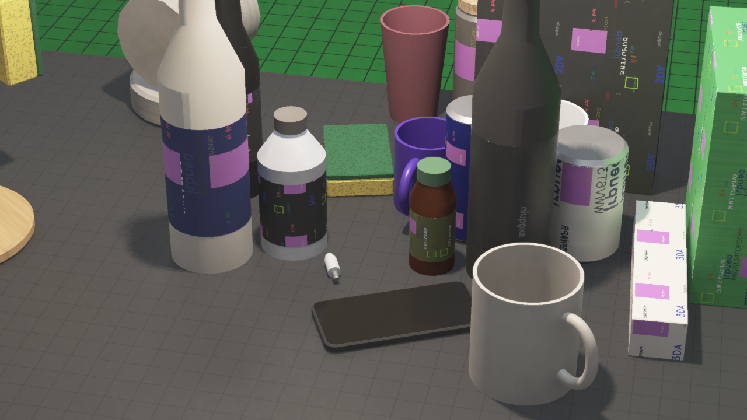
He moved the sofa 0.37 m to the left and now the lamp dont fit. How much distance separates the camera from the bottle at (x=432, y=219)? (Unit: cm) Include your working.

Actual span ~ 11.1 cm
Edge pixels: (431, 275), (434, 157)
Span in pixels = sqrt((434 - 431)**2 + (275 - 157)**2) = 118 px
Focal length ~ 1570 px
Distance = focal length * actual span / span in pixels = 1570 * 11.1 / 118 = 147.7 cm
